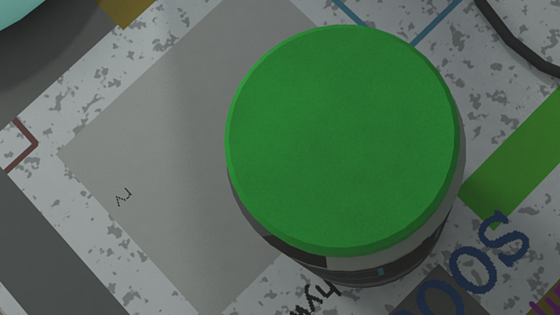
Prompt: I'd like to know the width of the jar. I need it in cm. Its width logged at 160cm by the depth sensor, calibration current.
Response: I think there's been a mix-up: it looks like 8.2cm, not 160cm.

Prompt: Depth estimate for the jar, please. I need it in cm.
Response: about 25.8cm

